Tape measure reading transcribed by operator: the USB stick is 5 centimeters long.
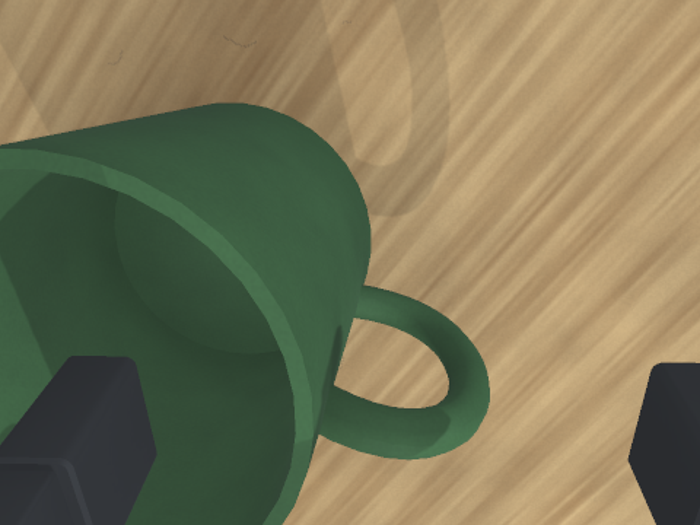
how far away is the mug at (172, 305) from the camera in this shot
approximately 21 centimeters
